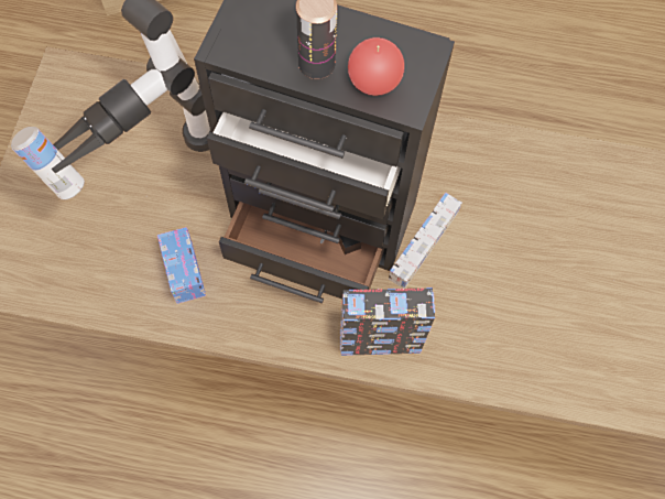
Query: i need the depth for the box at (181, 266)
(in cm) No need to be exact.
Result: ~159 cm
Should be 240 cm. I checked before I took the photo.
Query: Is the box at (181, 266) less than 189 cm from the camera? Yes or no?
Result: no
